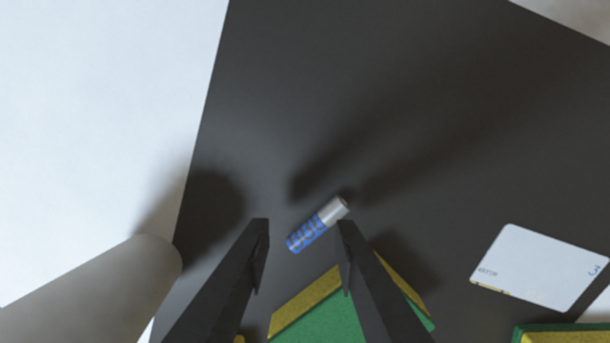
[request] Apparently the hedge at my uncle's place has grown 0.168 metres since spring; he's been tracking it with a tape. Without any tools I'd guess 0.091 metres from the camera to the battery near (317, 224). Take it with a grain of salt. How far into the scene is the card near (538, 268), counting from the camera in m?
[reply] 0.169 m
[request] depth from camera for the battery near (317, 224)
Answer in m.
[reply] 0.15 m
